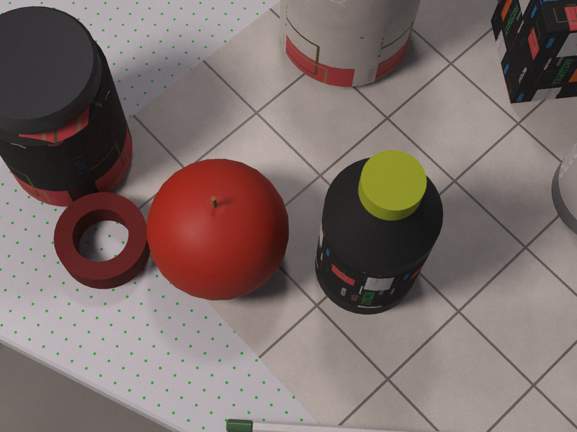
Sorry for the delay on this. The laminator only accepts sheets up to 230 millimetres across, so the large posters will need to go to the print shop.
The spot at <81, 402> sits 1315 millimetres from the camera.
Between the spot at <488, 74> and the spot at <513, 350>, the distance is 179 millimetres.
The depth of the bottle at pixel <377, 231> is 429 millimetres.
